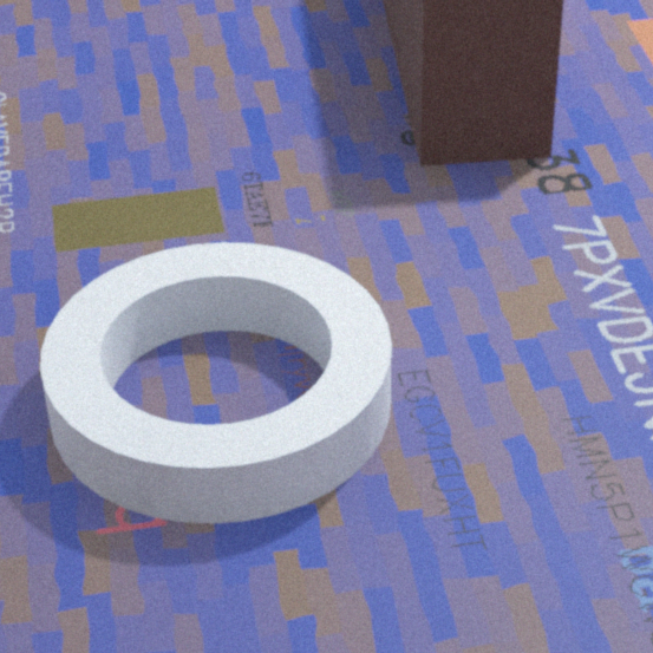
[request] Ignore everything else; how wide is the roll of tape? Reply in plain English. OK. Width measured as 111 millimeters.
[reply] 111 millimeters
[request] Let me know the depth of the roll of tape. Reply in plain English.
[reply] It's 523 millimeters away.
